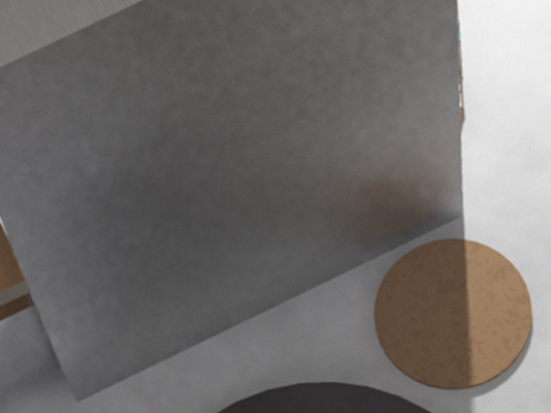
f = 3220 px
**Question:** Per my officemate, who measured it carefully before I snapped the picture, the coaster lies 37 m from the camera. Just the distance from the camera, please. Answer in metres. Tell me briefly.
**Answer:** I think there's been a mix-up: it looks like 1.9 m, not 37 m.

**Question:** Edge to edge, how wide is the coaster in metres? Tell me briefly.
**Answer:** I'd put it at 0.09 m.

